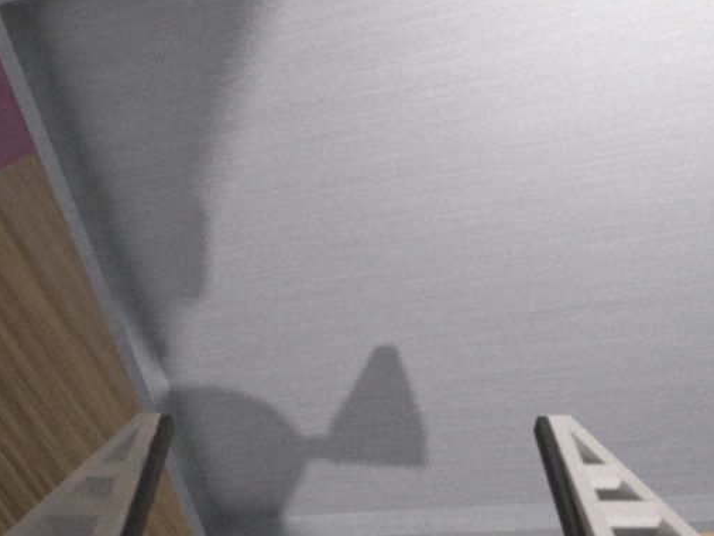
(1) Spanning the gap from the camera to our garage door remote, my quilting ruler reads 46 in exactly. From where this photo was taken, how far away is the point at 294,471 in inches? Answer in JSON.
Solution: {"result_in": 10.8}
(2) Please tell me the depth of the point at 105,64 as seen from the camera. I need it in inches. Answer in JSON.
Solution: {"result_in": 8.4}
